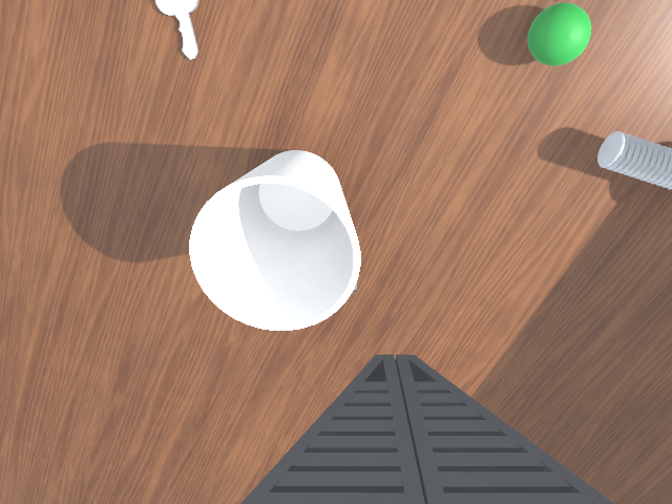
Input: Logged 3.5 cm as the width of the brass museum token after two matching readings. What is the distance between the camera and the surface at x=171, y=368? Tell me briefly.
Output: Close to 34.6 cm.
